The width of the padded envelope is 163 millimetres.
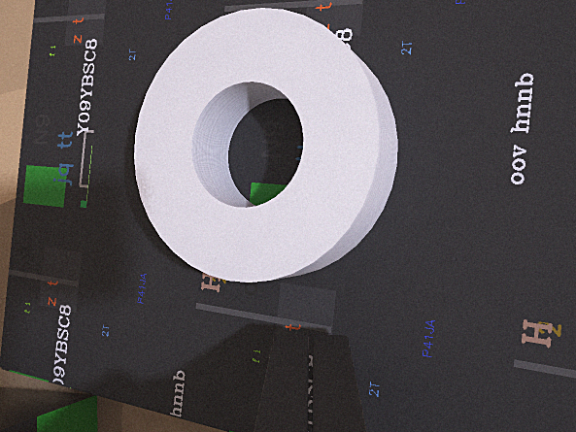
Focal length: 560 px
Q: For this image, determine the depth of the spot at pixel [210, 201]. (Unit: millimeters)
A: approx. 145 millimetres
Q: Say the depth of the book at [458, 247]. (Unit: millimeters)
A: approx. 138 millimetres
